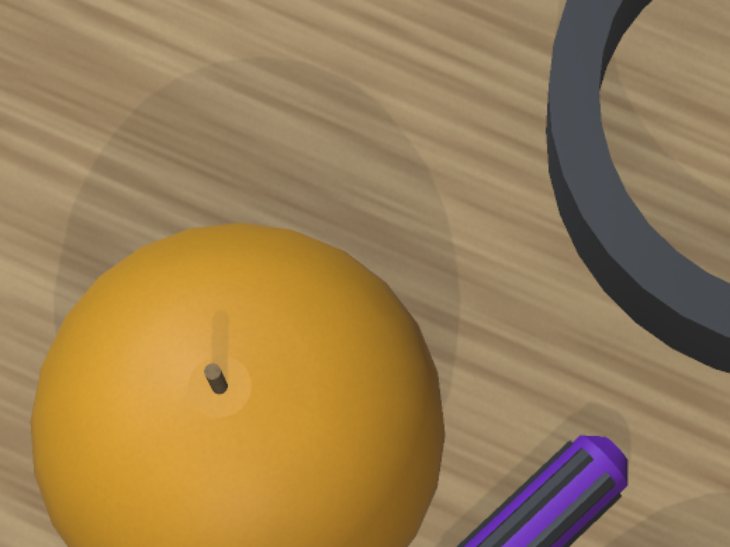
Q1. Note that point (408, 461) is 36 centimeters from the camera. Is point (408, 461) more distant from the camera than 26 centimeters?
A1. yes

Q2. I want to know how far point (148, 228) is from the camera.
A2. ~42 centimeters

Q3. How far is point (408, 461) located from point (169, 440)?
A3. ~4 centimeters

